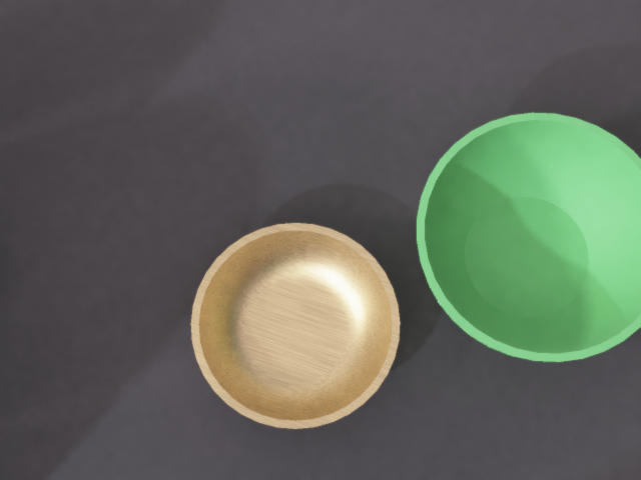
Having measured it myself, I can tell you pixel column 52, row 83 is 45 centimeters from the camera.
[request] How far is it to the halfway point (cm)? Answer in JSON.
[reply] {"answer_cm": 22.5}
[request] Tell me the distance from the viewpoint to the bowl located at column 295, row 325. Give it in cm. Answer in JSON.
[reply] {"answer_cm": 42}
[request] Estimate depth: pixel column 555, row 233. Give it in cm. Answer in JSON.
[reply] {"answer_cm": 43.1}
